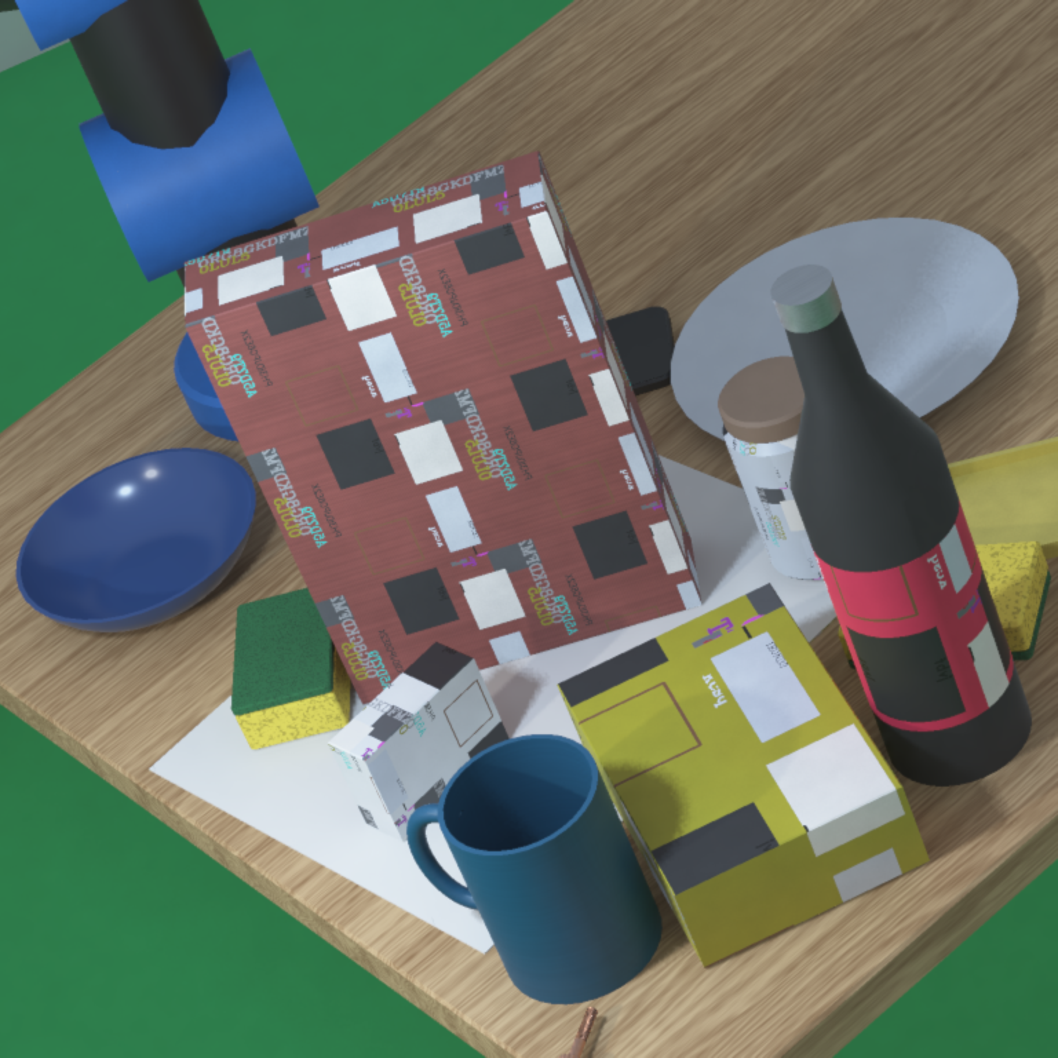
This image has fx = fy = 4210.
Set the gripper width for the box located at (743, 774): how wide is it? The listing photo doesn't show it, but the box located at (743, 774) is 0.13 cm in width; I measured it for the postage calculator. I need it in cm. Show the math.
0.13 cm can't be right, so I'll go by the picture.
Depth ≈ 211.6 cm
Edge pixels: (628, 827), (857, 718)
Span in the image = √((857 − 628)² + (827 − 718)²) = 254 px
Real span = depth × span in the image ÷ focal length = 211.6 × 254 ÷ 4210 = 12.8 cm
